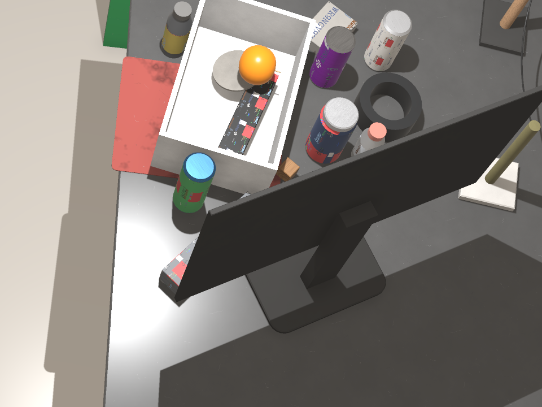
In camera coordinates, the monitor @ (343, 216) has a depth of 2 m.
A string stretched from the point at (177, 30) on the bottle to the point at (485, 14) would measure 0.6 m.
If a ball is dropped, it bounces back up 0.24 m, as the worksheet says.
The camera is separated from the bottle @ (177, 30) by 2.3 m.
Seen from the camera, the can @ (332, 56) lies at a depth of 2.3 m.
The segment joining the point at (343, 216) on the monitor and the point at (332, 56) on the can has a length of 0.4 m.
